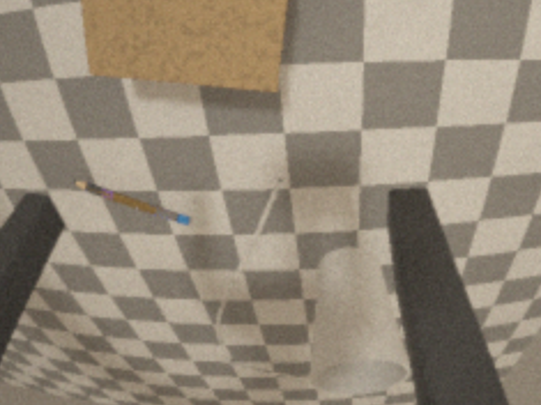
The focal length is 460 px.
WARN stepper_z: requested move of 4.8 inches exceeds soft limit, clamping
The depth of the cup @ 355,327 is 12.5 inches.
